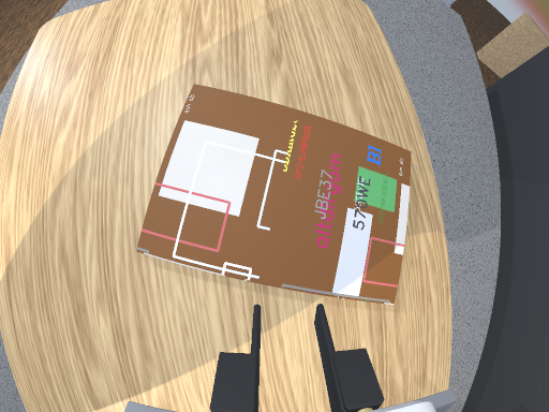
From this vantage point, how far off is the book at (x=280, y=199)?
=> I'd estimate 19 centimeters.
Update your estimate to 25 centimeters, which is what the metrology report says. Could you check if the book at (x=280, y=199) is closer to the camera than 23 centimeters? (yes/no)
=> no
